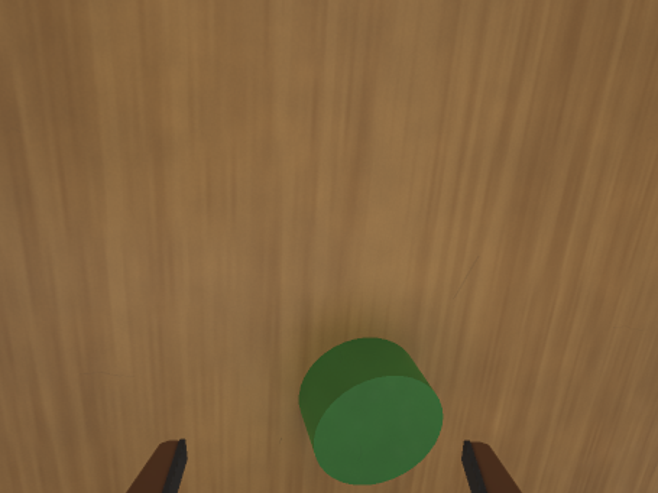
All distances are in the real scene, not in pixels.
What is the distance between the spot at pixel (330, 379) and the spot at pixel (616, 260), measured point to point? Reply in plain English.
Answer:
Around 0.13 m.
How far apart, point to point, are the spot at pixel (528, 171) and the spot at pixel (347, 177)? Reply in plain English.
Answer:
That's roughly 0.069 m.
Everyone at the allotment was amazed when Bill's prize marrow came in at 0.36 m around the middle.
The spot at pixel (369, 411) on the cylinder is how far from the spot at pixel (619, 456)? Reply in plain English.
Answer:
It comes to 0.166 m.
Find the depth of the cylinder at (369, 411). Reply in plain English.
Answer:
Approximately 0.202 m.
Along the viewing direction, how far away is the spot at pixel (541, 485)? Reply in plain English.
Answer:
Around 0.283 m.
